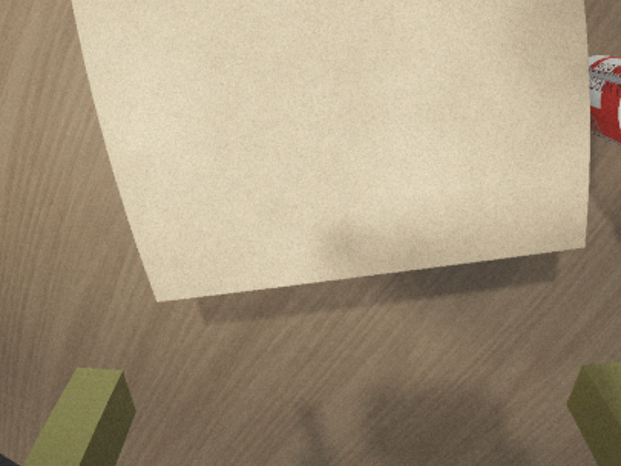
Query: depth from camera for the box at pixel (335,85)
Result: About 7.4 inches from the camera.
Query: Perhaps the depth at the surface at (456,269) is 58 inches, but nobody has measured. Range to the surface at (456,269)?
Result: 11.3 inches or so.
